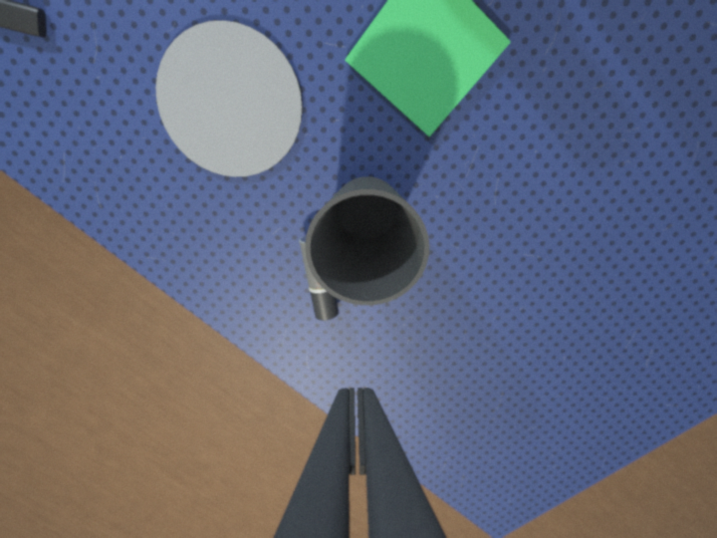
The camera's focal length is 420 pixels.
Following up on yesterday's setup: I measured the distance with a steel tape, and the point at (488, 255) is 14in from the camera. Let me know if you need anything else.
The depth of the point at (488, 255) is 14in.
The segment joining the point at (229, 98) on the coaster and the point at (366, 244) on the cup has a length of 6in.
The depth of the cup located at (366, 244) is 13in.
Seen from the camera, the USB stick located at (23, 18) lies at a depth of 11in.
